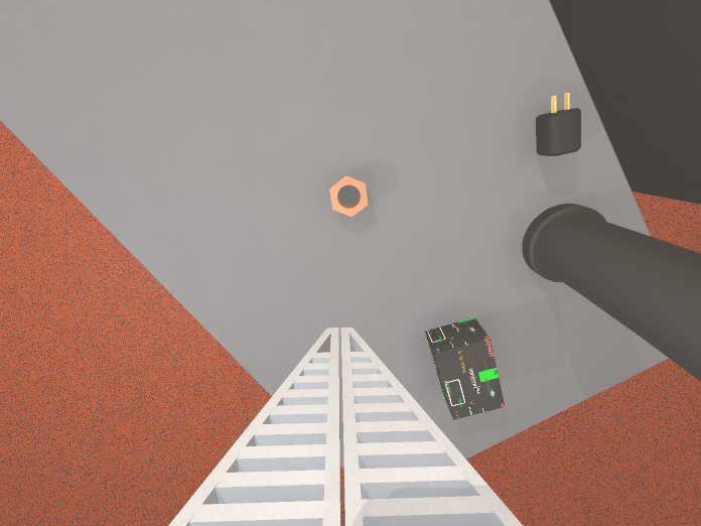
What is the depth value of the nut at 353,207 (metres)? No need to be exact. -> 0.37
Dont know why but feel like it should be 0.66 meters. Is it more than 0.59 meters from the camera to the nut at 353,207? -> no
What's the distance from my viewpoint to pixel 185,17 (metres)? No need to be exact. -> 0.32
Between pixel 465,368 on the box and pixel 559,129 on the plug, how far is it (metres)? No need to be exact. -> 0.27
